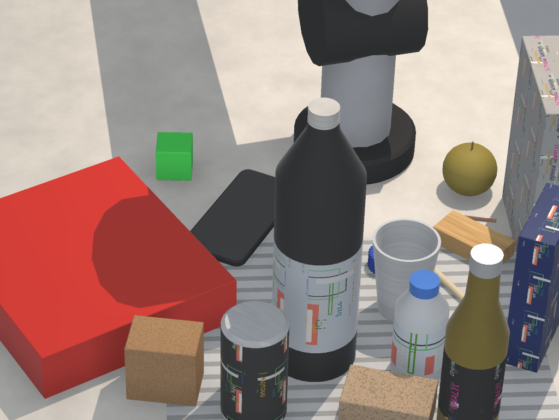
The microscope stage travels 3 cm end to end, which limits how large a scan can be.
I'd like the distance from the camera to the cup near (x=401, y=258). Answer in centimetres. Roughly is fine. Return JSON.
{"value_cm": 193}
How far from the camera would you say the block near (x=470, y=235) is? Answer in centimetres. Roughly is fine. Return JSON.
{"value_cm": 200}
